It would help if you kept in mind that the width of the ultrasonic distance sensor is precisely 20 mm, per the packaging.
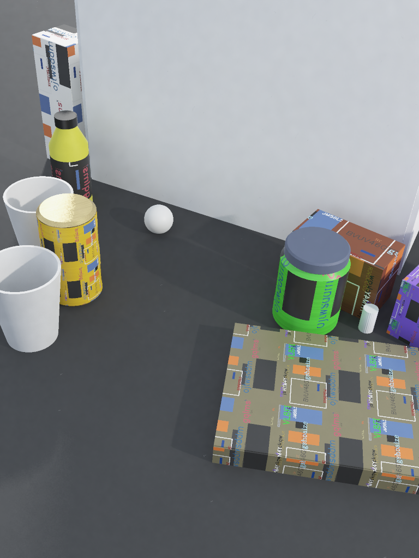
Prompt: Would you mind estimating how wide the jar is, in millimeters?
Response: Approximately 74 mm.

